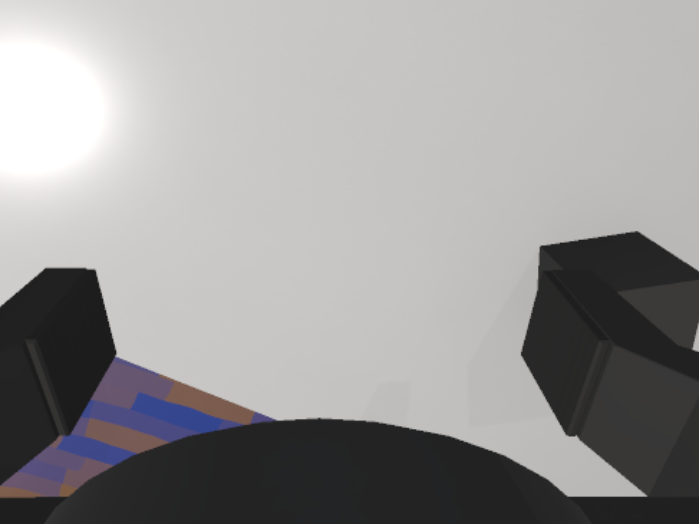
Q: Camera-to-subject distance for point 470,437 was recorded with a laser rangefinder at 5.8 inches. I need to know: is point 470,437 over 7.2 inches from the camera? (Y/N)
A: N.
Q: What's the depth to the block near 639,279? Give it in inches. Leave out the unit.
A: 4
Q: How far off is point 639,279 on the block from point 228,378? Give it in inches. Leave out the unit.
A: 4
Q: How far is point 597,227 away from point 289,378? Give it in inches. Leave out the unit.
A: 3.4
